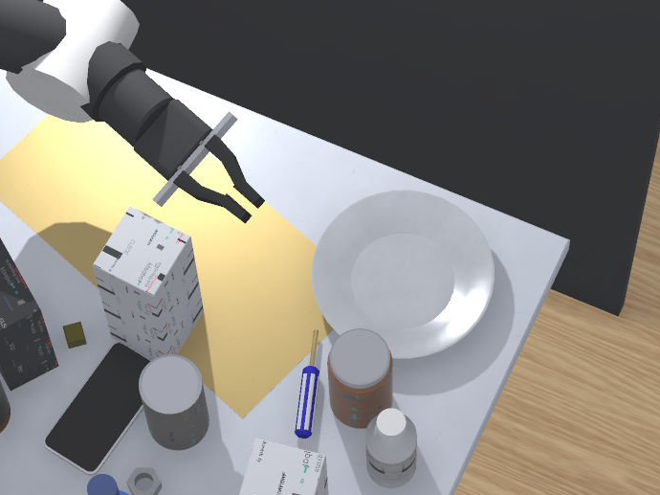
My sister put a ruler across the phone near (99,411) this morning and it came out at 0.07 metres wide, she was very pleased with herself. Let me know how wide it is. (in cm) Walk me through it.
True size ≈ 7.0 cm (from the question)
There's nothing to calculate: the width is 7.0 cm.
